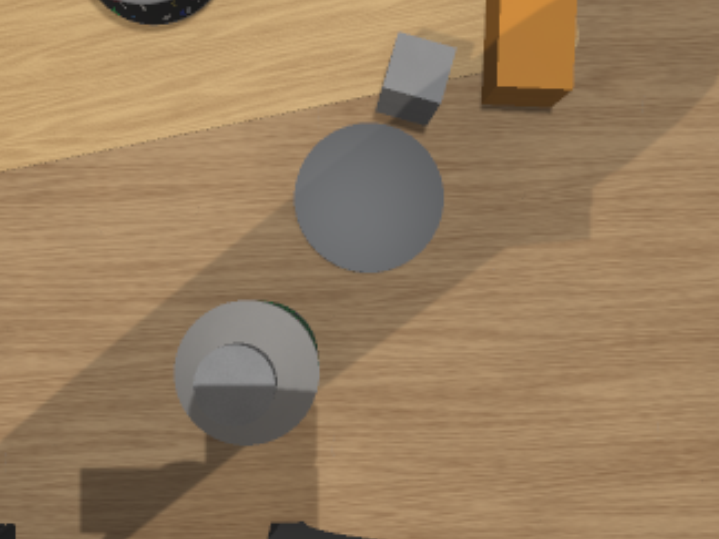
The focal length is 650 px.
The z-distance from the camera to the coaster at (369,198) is 0.379 m.
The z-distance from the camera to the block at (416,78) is 0.344 m.
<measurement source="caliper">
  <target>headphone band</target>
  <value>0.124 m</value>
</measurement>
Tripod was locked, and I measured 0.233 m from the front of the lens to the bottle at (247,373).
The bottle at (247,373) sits 0.233 m from the camera.
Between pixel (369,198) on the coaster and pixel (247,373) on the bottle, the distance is 0.173 m.
